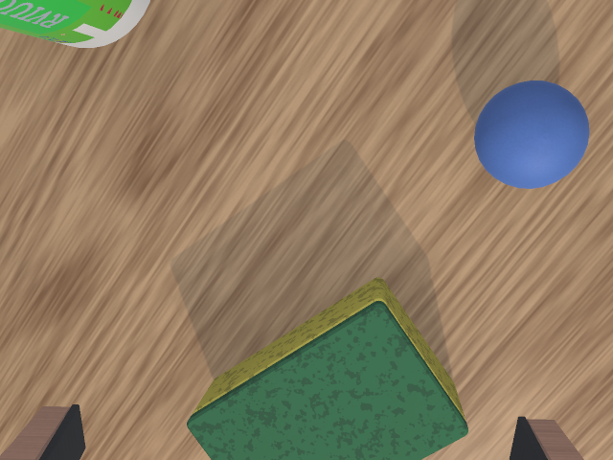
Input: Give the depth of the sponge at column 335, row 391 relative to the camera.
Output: 21.4 centimeters.
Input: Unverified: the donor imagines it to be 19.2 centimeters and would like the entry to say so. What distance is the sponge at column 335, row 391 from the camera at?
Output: 21.4 centimeters.
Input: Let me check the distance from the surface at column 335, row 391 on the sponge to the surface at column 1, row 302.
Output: 17.2 centimeters.
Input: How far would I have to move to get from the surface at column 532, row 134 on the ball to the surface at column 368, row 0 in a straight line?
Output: 8.7 centimeters.
